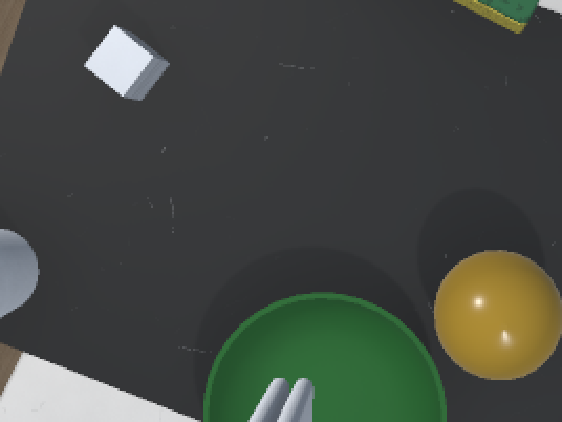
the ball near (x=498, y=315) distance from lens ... 0.37 meters.
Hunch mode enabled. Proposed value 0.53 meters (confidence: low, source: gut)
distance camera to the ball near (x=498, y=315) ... 0.37 meters.
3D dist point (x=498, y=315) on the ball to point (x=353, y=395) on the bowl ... 0.11 meters.
